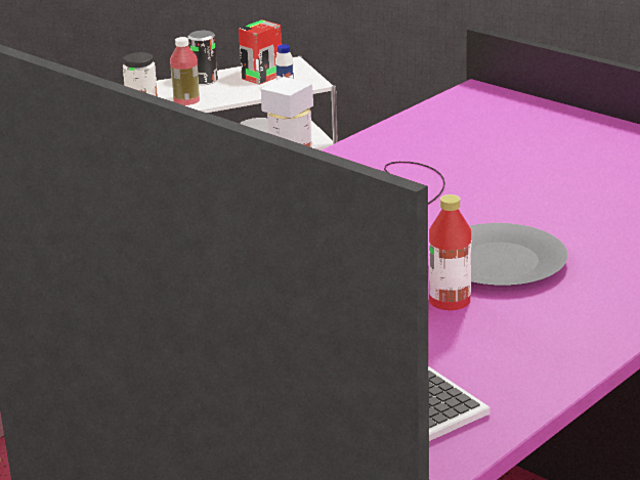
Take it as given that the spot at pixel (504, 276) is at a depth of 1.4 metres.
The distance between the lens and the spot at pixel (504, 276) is 1.4 metres.
